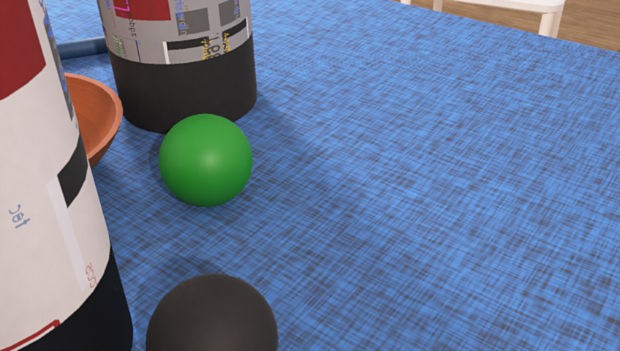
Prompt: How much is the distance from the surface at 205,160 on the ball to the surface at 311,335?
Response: Around 81 millimetres.

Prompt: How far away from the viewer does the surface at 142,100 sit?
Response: Around 318 millimetres.

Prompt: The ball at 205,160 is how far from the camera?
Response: Around 251 millimetres.

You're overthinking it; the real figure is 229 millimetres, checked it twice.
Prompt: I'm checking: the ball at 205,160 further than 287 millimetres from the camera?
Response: No.

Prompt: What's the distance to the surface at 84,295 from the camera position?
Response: Around 163 millimetres.

